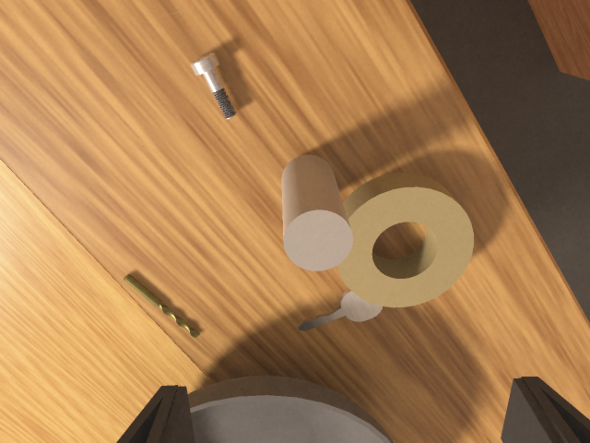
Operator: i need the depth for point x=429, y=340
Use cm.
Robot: 27.9
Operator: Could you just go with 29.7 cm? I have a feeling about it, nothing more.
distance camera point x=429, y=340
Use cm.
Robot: 27.9
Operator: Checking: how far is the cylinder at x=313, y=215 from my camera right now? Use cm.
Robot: 17
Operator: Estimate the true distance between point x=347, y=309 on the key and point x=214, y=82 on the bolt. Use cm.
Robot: 14
